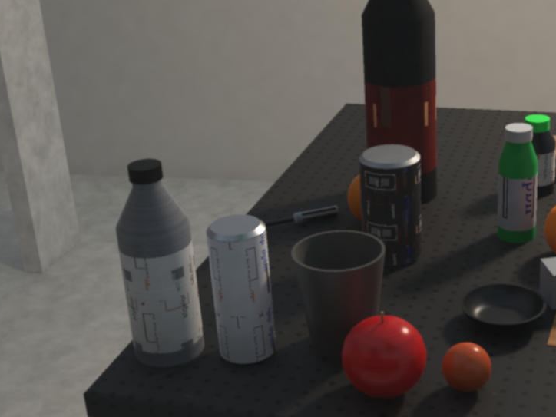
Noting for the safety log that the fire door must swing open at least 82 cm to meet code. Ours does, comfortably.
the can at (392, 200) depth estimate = 106.7 cm.
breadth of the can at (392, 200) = 6.4 cm.
